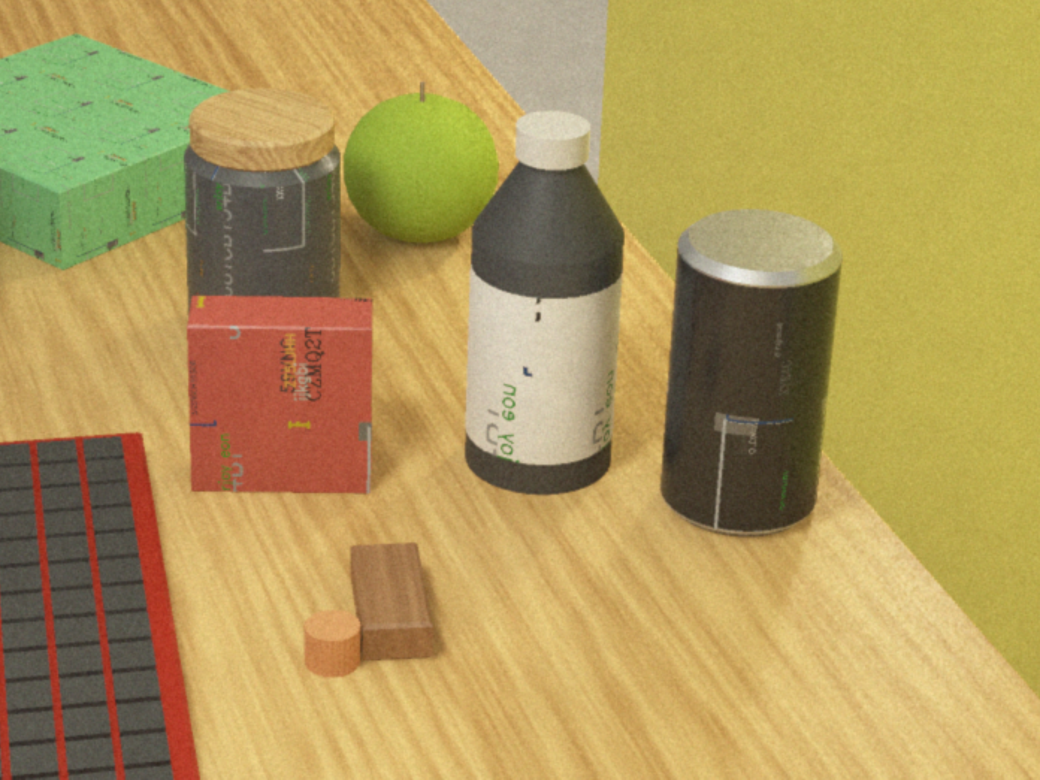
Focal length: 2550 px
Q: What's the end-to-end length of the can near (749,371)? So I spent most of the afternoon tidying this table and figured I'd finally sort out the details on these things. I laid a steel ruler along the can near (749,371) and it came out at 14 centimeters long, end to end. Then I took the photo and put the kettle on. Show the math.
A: Actual size ≈ 14.0 cm, as given
Answer: 14.0 cm
